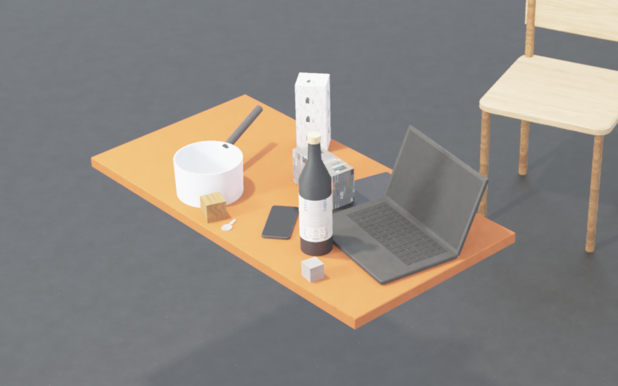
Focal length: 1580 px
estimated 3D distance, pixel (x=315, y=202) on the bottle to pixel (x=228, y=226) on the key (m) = 0.29
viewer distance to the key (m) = 3.78
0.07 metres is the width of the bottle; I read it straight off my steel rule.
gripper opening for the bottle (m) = 0.07
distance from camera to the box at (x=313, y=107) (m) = 3.83
